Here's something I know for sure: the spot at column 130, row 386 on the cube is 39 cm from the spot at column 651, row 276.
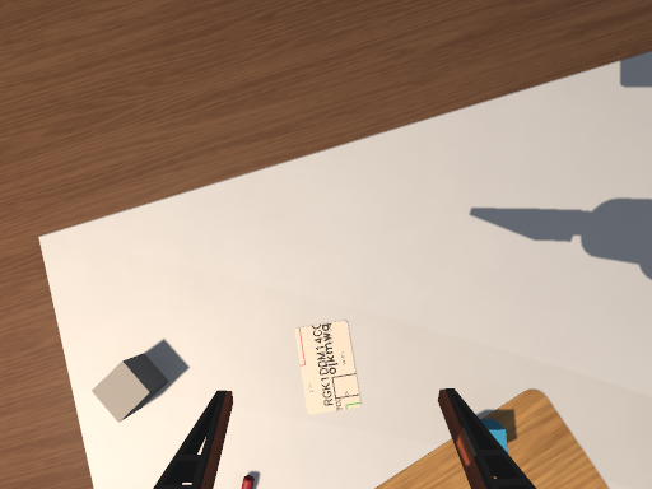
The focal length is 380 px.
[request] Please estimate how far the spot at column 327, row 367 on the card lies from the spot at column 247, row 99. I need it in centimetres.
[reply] 70.3
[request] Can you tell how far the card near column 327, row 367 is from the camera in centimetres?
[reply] 29.3
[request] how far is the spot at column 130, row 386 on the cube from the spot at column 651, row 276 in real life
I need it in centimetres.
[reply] 39
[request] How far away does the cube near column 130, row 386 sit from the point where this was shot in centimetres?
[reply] 26.9
